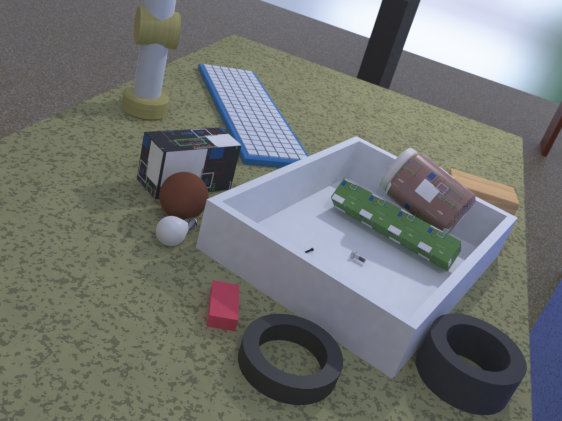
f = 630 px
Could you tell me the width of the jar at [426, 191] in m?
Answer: approximately 0.081 m
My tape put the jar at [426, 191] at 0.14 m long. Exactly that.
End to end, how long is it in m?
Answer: 0.14 m
